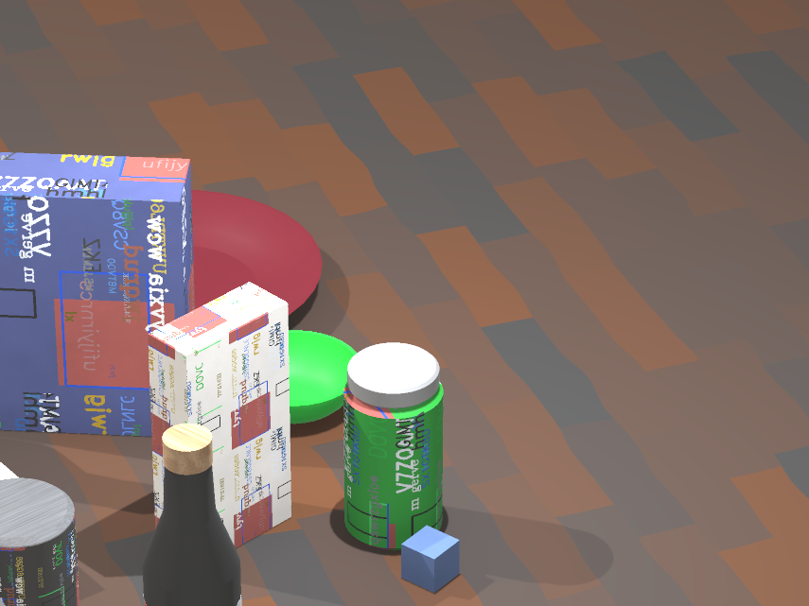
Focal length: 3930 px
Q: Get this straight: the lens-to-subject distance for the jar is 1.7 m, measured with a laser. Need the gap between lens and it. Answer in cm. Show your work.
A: Distance = 170.0 cm (as stated)
There's nothing to calculate: the depth is 170.0 cm.
